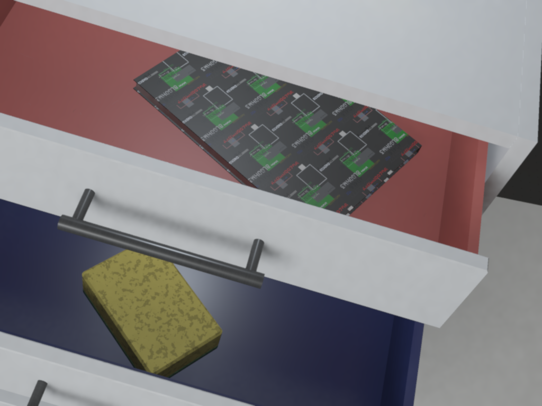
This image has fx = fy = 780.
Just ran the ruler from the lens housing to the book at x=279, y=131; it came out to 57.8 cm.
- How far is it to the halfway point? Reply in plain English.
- That comes to 28.9 cm.
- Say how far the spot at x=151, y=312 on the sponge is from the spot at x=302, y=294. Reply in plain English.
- From the spot at x=151, y=312 on the sponge to the spot at x=302, y=294 it is 12.9 cm.
